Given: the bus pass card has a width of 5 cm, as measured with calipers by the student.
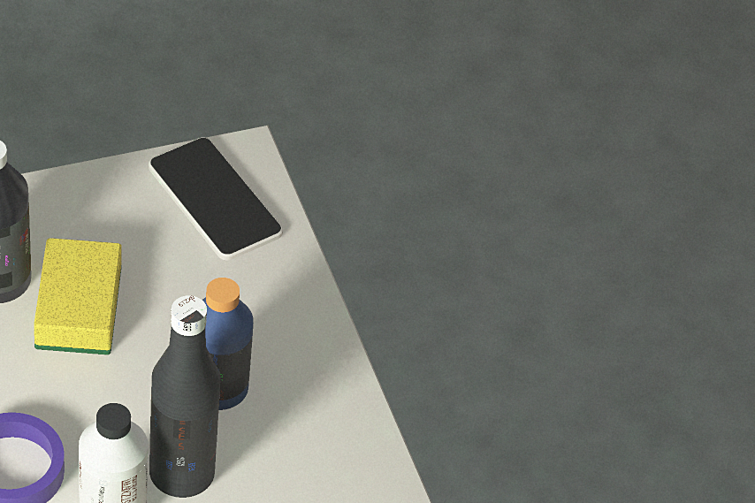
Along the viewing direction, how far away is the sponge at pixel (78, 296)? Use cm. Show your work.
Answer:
Actual size ~ 7.4 cm
Edge pixels: (39, 291), (116, 301)
Size in the image = sqrt((116 - 39)**2 + (301 - 291)**2) = 78 px
Focal length ~ 2470 px
Distance = focal length * actual size / size in the image = 2470 * 7.4 / 78 = 234.3 cm
